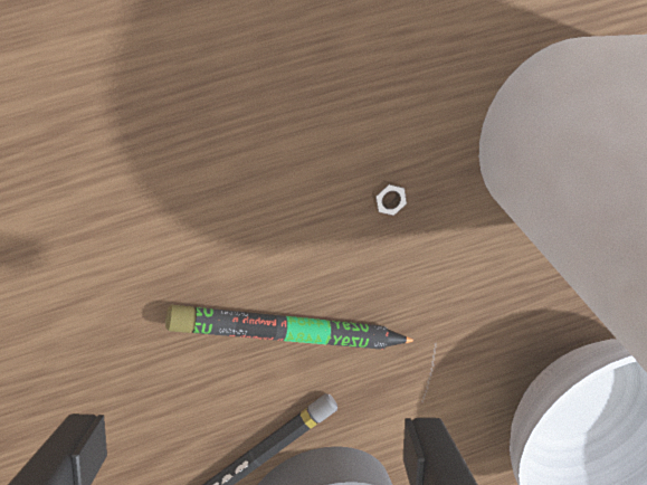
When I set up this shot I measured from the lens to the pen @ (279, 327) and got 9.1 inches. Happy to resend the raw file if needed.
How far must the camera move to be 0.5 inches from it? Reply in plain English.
That comes to 8.6 inches.
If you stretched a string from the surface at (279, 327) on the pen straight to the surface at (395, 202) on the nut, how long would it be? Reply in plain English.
2.6 inches
